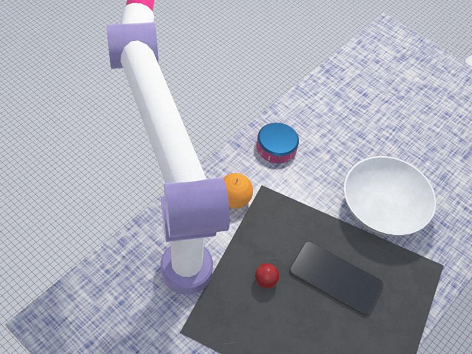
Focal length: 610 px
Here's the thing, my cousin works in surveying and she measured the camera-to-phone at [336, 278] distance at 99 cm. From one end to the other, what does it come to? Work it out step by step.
Distance = 99.0 cm (your figure)
Opposite edges: (297, 256), (376, 299)
Size in the image = sqrt((376 - 297)**2 + (299 - 256)**2) = 90 px
Physical size = distance * size in the image / focal length = 99.0 * 90 / 610 = 14.6 cm
